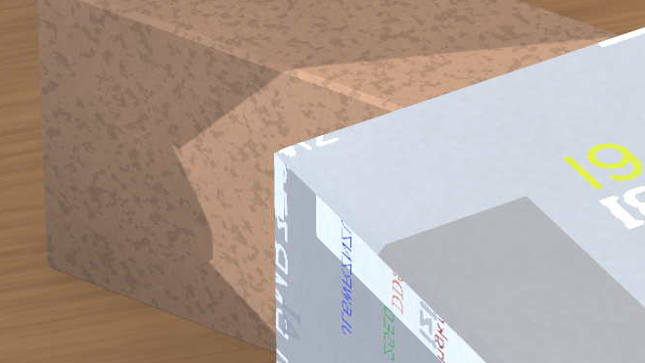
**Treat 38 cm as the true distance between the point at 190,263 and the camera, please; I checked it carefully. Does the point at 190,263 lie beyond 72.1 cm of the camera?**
no

